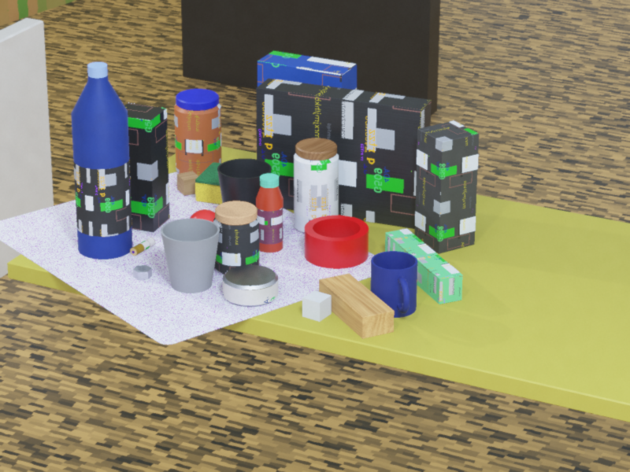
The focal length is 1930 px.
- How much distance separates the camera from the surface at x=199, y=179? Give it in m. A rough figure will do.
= 3.3
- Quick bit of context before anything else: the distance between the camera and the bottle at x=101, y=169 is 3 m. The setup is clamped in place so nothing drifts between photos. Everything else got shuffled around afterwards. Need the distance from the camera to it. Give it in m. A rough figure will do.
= 3
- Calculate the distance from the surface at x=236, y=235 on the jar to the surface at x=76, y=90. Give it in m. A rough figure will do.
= 3.1
